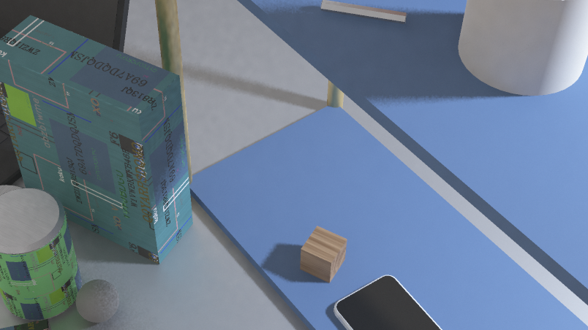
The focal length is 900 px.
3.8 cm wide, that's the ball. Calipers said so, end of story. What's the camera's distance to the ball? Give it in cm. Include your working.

True span ~ 3.8 cm (as stated)
Endpoints: (76, 301), (118, 301)
Span in the image = 118 - 76 = 42 px
Distance from the camera = focal length * true span / span in the image = 900 * 3.8 / 42 = 81.4 cm
